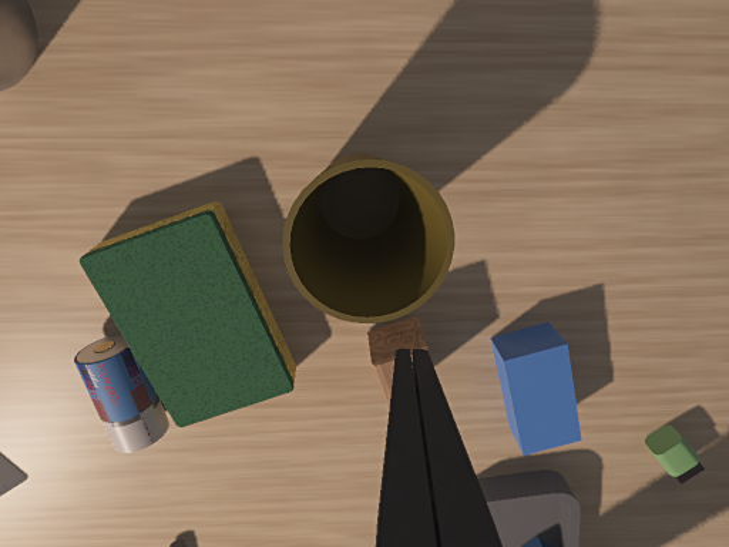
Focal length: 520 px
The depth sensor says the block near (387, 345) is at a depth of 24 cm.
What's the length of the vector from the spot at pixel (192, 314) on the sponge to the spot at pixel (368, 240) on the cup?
About 8.3 cm.
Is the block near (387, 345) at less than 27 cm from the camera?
Yes.
